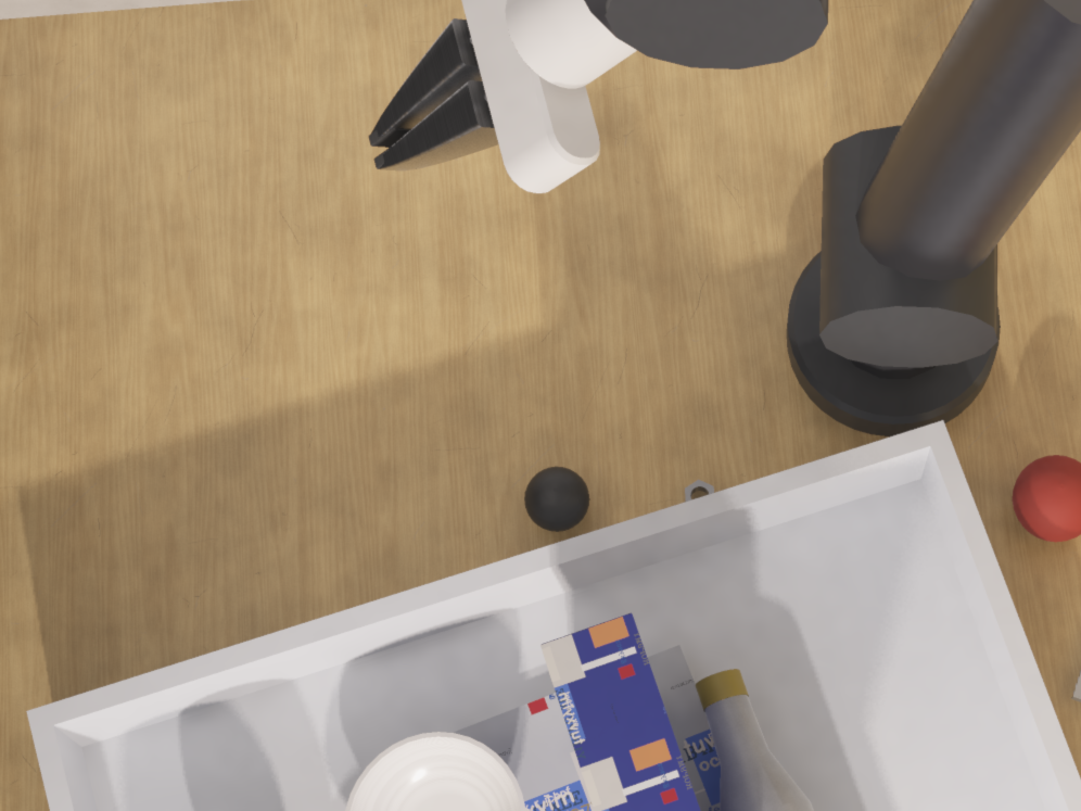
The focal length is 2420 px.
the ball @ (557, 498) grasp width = 4 centimetres
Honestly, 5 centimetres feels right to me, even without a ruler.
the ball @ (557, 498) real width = 4 centimetres
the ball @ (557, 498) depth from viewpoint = 157 centimetres
